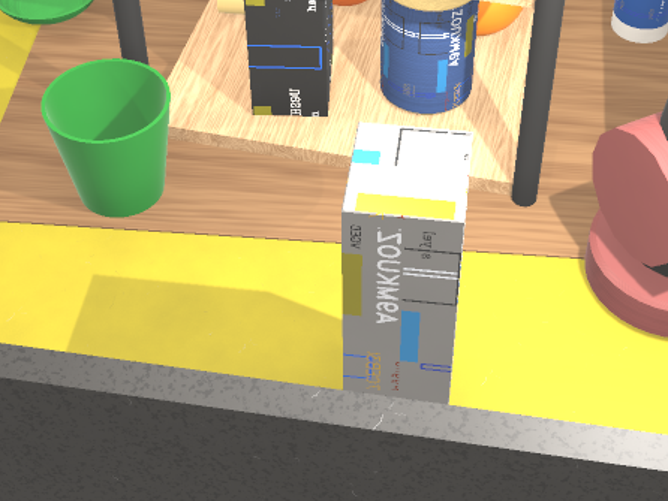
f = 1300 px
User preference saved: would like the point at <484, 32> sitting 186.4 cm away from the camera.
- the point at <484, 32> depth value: 106.4 cm.
